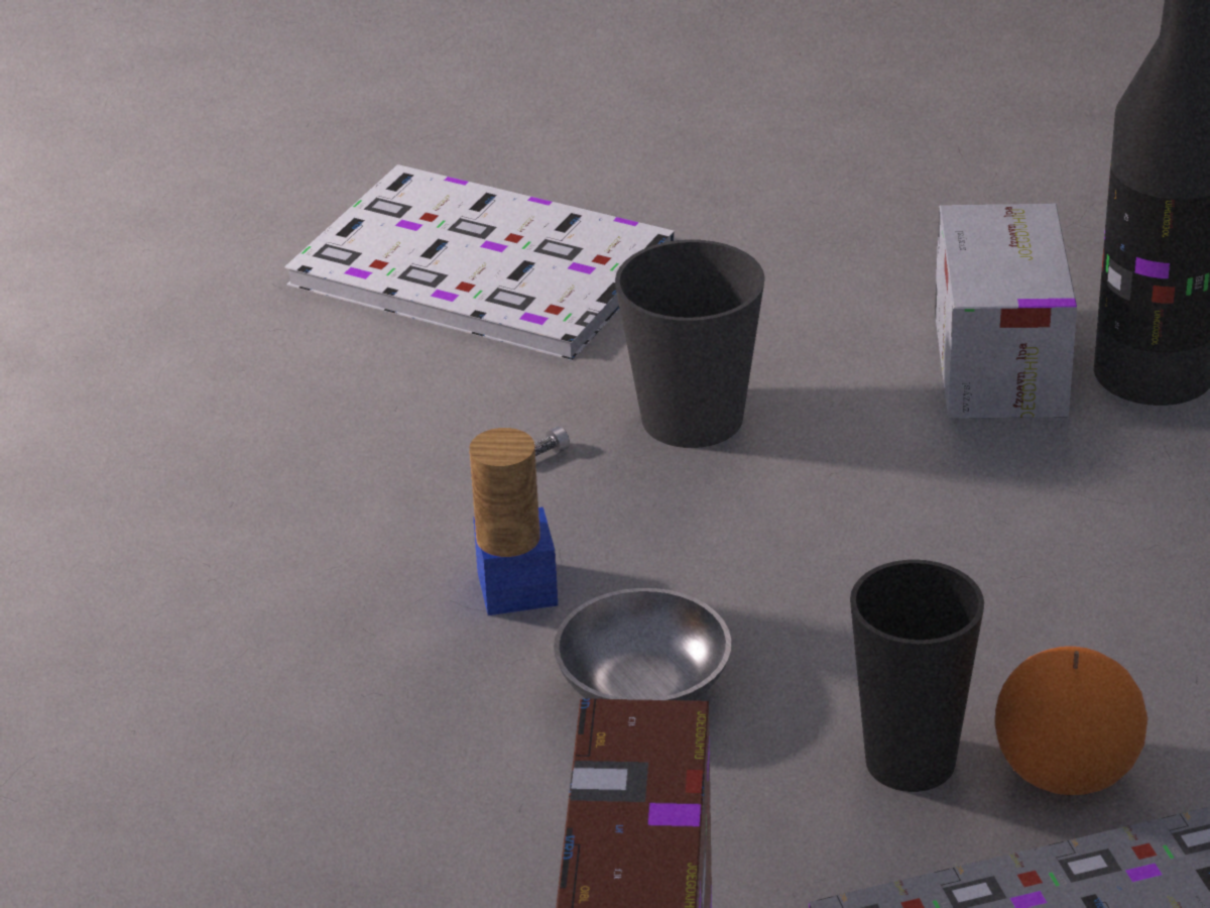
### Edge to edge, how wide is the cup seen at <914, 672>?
~6 centimetres

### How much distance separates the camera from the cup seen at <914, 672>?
~141 centimetres

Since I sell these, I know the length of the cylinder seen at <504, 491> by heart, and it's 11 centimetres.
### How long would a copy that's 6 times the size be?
66 centimetres

